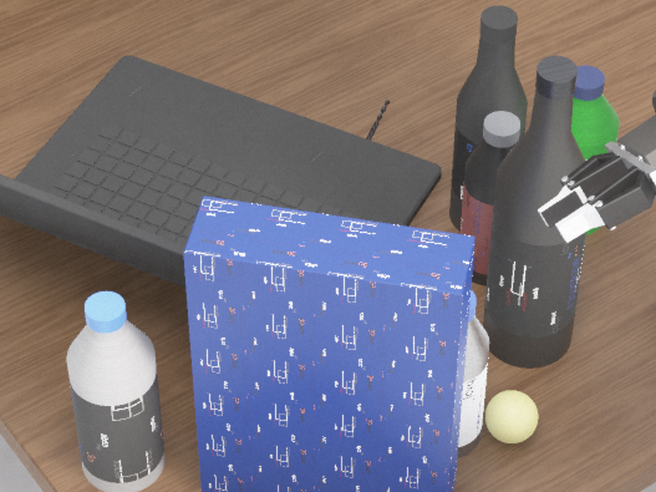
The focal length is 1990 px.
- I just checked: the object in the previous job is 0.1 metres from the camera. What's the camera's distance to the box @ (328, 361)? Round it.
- It's about 1.4 metres away.
